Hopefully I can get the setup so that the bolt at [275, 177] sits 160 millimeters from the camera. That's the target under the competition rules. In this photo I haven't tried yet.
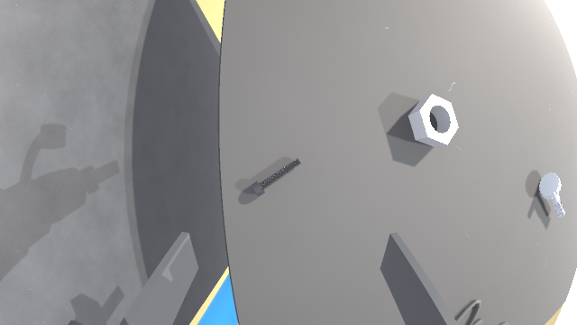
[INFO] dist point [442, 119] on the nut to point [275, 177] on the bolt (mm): 157
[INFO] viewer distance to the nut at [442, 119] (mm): 163
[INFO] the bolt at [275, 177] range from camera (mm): 165
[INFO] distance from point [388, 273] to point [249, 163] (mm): 127
